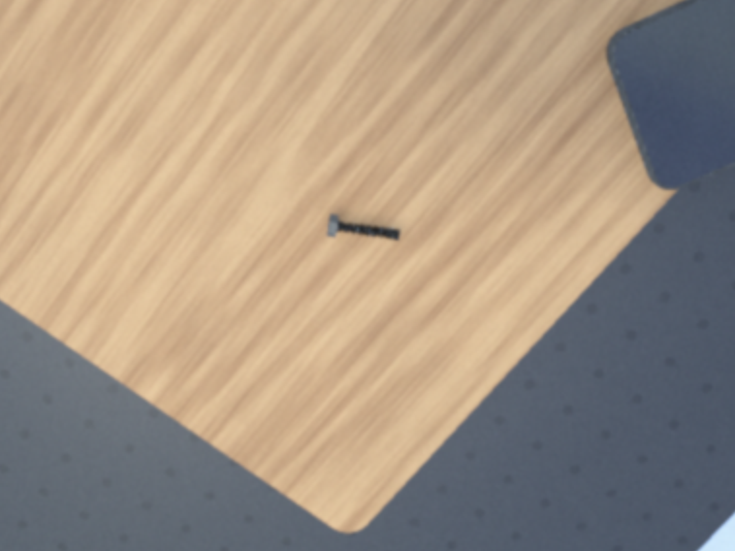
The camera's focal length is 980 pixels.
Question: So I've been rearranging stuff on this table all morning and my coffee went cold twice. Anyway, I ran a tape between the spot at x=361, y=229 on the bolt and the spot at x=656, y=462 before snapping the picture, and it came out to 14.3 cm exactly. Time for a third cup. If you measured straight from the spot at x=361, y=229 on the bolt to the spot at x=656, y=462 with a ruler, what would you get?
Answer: 14.3 cm.

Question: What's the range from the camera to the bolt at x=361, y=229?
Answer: 33 cm.

